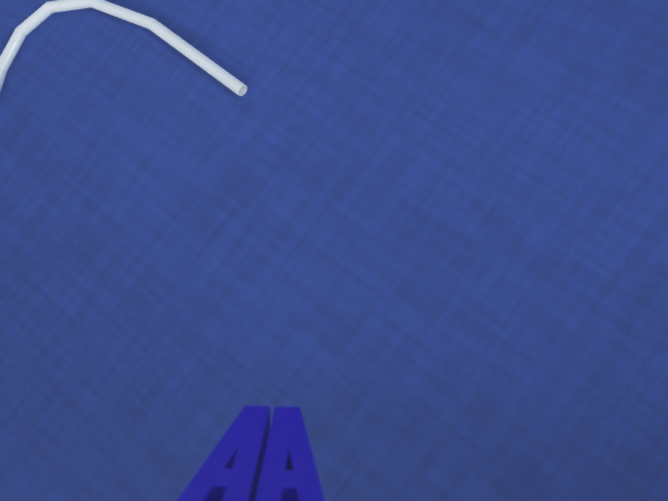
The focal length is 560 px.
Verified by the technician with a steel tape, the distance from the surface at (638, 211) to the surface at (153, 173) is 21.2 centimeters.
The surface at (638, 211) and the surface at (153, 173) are 21.2 centimeters apart.
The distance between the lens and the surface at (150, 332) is 25 centimeters.
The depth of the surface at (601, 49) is 24 centimeters.
